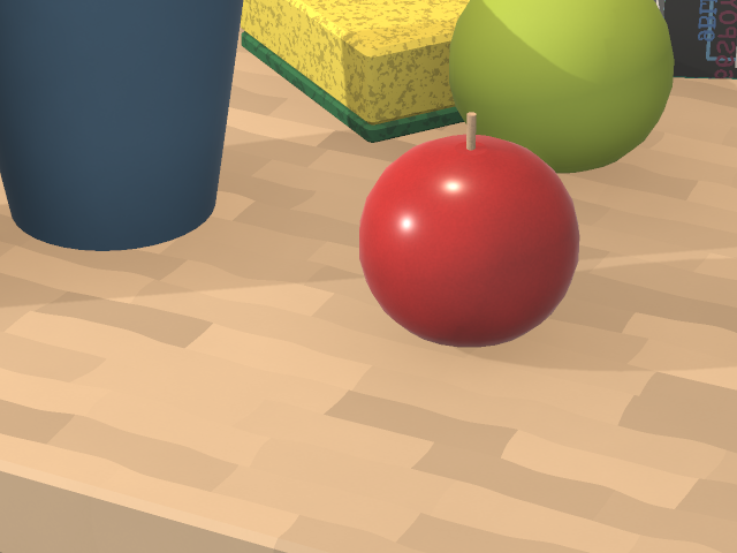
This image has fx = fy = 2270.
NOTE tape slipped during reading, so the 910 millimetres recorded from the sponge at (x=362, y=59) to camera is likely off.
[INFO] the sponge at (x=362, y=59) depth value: 744 millimetres
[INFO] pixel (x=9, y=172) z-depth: 687 millimetres
